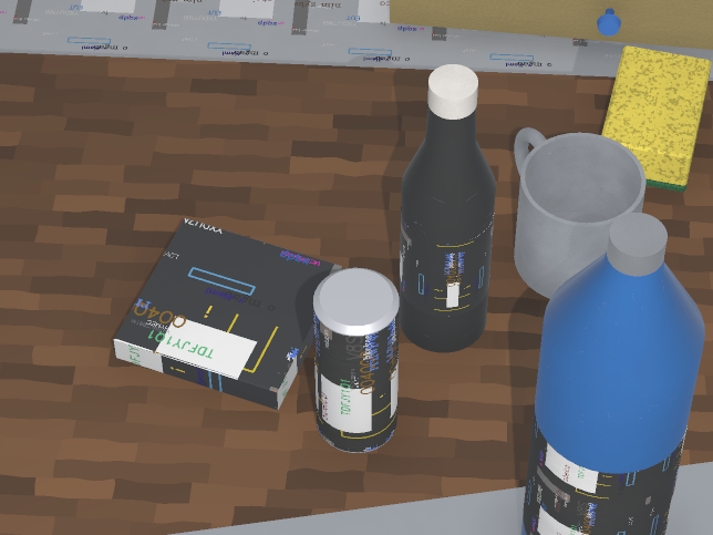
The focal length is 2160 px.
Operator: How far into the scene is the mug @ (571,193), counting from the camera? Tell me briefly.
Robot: The camera is separated from the mug @ (571,193) by 1.519 m.
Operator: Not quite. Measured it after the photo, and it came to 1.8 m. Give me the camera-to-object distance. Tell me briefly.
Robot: The camera sees the mug @ (571,193) at a depth of 1.8 m.
